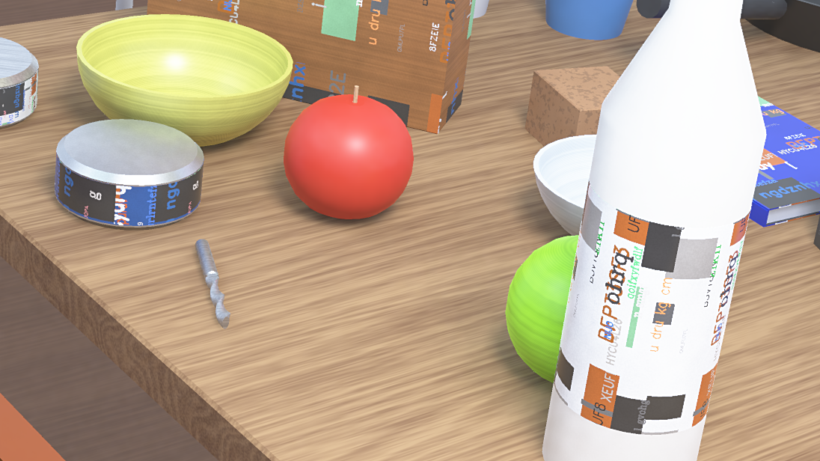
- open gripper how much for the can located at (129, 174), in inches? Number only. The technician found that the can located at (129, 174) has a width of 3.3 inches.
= 3.3
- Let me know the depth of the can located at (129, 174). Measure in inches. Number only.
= 43.6
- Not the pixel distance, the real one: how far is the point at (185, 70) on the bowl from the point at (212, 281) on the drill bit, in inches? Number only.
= 10.5
